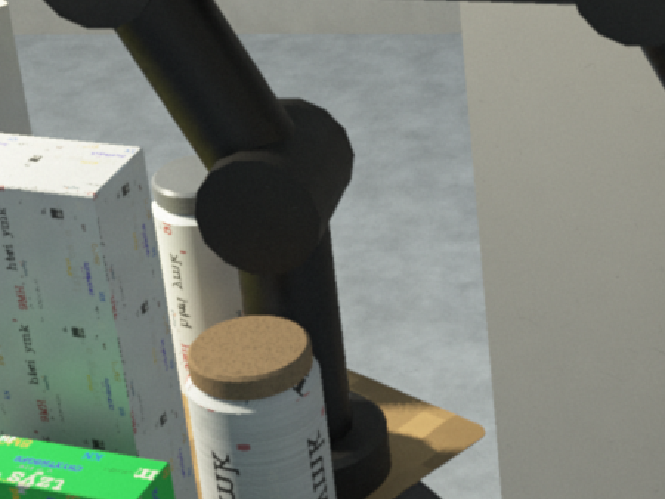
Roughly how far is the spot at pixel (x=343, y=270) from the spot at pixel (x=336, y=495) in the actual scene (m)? 1.88
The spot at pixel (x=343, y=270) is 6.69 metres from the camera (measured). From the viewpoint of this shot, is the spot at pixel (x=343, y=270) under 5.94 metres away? No
